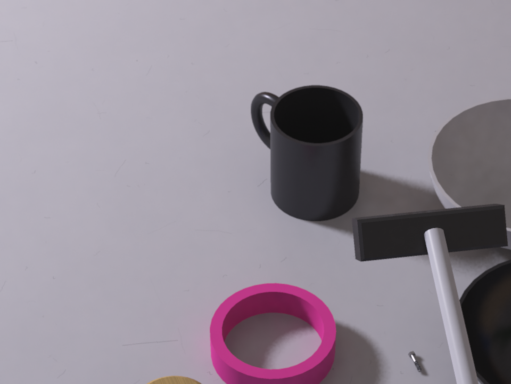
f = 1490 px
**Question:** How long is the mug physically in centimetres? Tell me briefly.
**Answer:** About 11.1 centimeters, I think.

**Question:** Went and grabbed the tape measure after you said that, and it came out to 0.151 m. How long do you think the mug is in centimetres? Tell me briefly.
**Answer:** 15.1 centimeters end to end.

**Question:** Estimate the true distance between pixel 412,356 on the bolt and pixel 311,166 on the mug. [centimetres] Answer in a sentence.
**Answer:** It comes to 23.9 centimeters.

